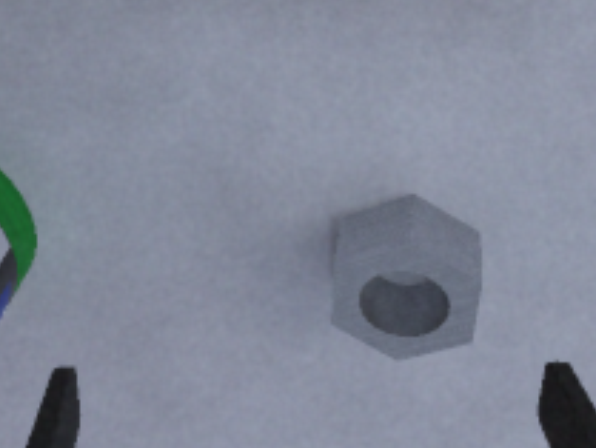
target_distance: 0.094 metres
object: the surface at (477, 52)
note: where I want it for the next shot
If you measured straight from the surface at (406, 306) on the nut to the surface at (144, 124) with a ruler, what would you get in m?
0.091 meters.
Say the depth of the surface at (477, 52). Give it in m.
0.213 meters.
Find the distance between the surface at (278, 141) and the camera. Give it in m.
0.238 meters.
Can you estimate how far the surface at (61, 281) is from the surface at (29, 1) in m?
0.101 meters.
